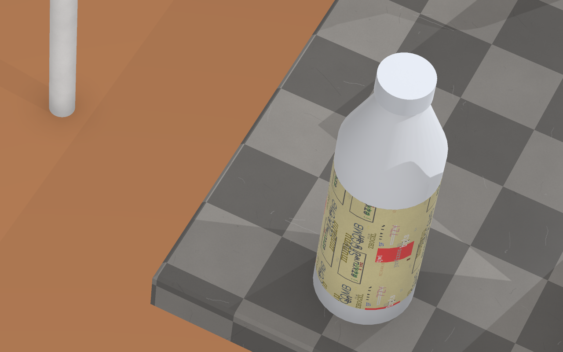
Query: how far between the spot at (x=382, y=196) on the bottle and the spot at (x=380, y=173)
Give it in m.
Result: My estimate is 0.015 m.
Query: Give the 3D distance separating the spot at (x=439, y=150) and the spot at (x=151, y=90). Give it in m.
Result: I'd say 1.316 m.
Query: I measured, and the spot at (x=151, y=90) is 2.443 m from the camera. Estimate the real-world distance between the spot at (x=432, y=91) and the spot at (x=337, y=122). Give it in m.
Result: It comes to 0.219 m.
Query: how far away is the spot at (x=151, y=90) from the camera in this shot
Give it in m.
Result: Depth: 2.443 m.
